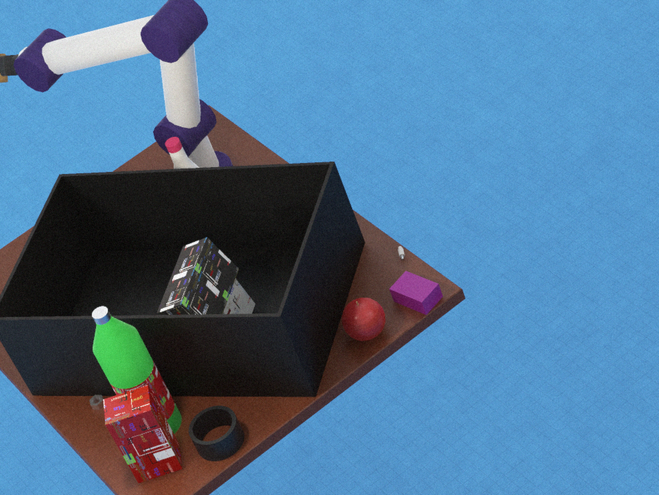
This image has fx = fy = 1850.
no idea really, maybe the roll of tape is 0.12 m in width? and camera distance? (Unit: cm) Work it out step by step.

Actual span ≈ 8.8 cm
Edges: (194, 444), (238, 422)
Span in pixels = √((238 - 194)² + (444 - 422)²) = 49 px
Distance = focal length · actual span / span in pixels = 1850 · 8.8 / 49 = 332.2 cm
